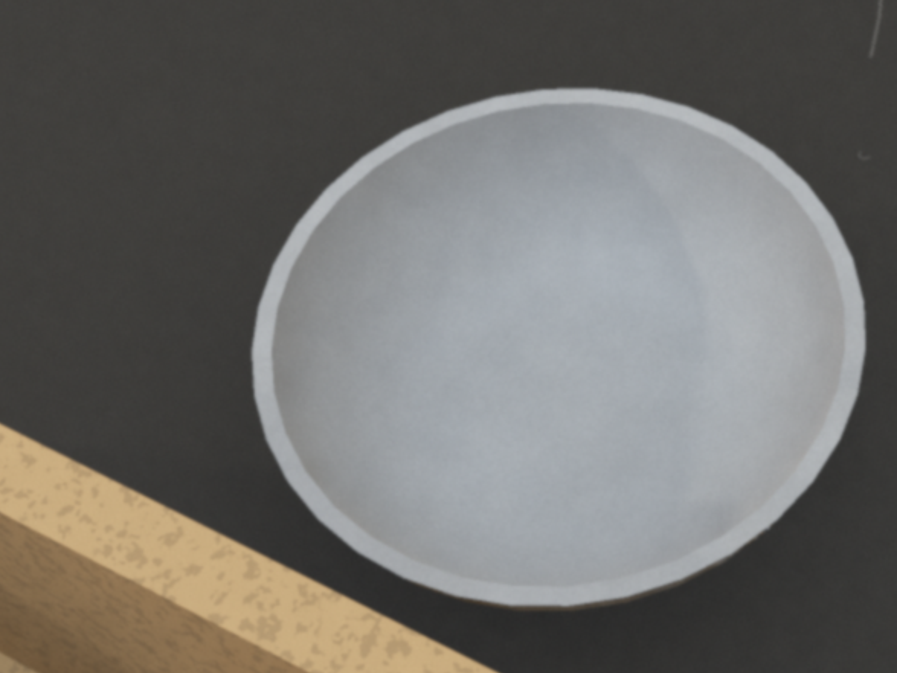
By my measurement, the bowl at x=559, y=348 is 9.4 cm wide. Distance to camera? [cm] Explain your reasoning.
Real size: about 9.4 cm (from the question)
Edges: (252, 349), (864, 349)
Size in pixels = 864 - 252 = 612 px
Focal length: about 2040 px
Distance from the camera = focal length * real size / size in pixels = 2040 * 9.4 / 612 = 31.3 cm
